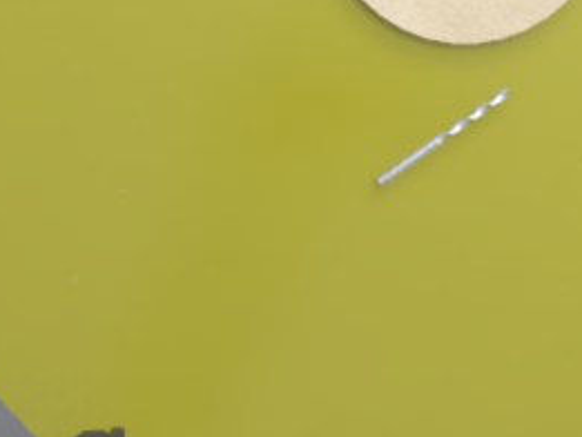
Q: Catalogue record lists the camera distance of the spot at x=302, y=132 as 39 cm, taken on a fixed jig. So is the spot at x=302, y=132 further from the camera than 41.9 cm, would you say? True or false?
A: False
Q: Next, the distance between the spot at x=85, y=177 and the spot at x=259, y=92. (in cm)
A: 7 cm
